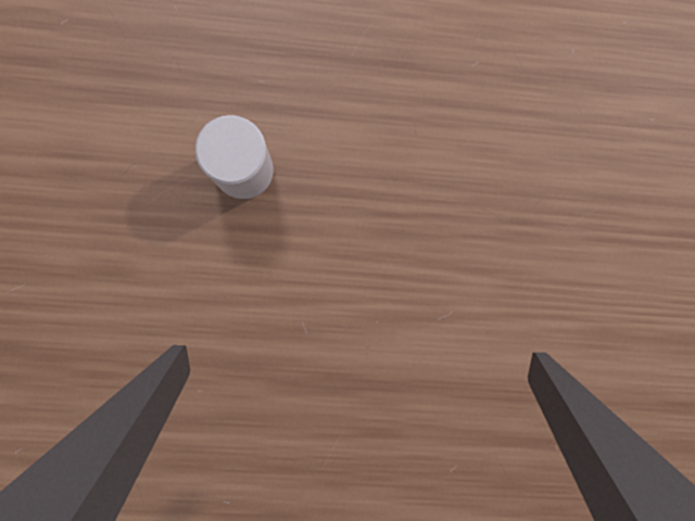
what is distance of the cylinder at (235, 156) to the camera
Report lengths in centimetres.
19.4 cm.

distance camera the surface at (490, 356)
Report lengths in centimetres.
23.5 cm.

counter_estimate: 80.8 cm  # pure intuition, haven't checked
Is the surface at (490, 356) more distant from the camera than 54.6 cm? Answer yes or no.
No.

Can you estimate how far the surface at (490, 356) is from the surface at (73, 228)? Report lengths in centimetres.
22.1 cm.

